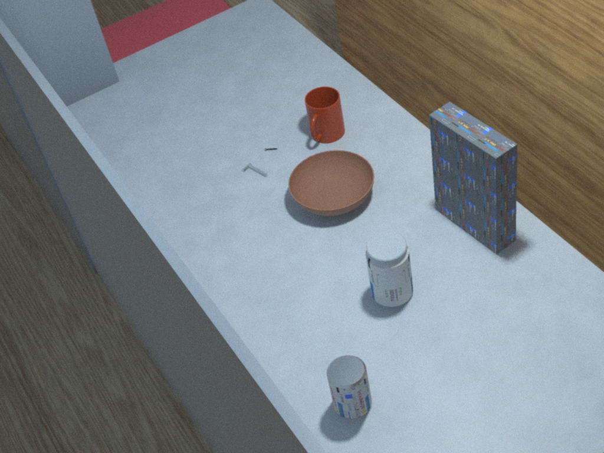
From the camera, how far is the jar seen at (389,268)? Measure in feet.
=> 6.2ft
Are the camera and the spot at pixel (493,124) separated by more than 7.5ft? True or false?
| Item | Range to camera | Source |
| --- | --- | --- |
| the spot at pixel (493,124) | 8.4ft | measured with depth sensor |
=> True
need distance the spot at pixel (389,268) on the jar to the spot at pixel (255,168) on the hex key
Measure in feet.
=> 1.9ft
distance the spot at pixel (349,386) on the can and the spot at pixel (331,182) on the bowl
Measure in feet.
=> 2.2ft
